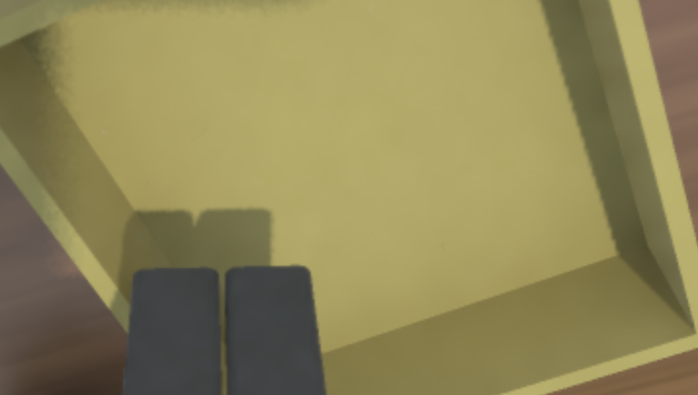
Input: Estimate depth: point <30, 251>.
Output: 15.9 cm.
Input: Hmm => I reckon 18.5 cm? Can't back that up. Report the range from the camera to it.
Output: 15.9 cm.
